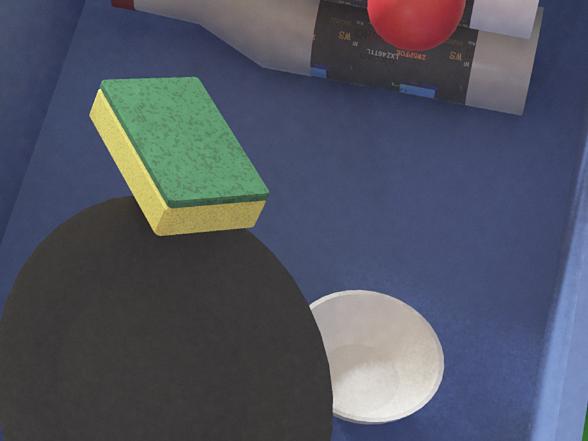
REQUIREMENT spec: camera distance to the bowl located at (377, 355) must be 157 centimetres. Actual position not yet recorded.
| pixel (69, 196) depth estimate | 110 centimetres |
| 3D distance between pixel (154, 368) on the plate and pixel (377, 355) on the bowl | 17 centimetres |
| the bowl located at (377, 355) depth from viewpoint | 101 centimetres |
